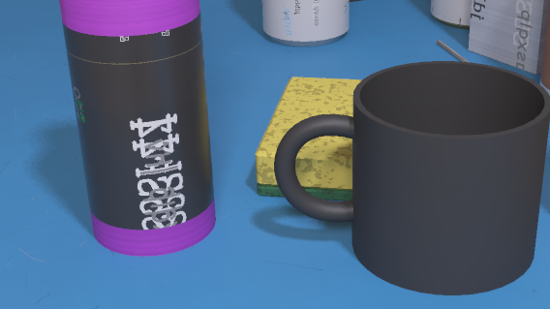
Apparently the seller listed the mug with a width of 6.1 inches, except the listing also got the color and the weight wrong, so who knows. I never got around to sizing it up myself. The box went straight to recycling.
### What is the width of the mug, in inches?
4.8 inches

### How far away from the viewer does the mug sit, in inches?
15.2 inches

